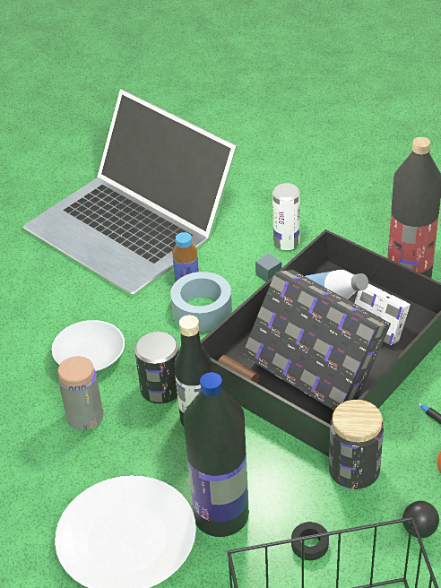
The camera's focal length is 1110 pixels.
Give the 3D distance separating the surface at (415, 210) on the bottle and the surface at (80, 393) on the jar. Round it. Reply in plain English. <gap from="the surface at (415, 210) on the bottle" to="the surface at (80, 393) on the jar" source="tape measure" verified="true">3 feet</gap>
It comes to 3 feet.
